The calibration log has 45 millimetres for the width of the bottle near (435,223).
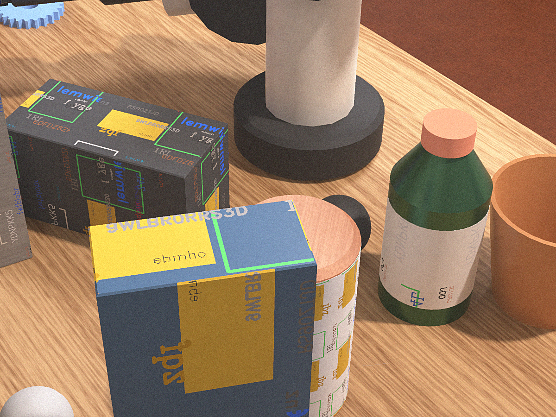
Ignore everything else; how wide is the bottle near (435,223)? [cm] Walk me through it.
Real size ≈ 4.5 cm (your figure)
No estimate is needed, so the answer is 4.5 cm.
